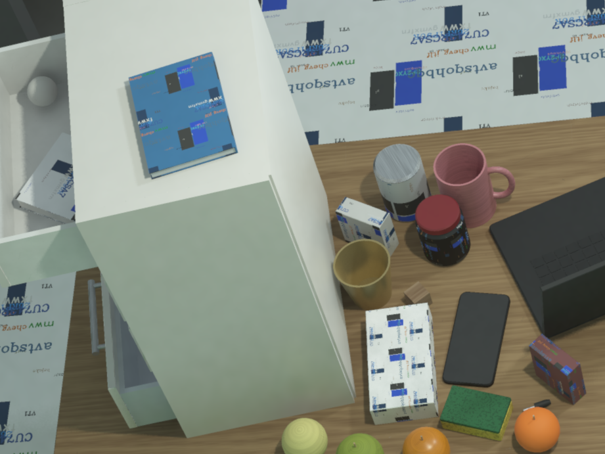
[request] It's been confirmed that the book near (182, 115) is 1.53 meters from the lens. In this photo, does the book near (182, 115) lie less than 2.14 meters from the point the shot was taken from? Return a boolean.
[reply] True
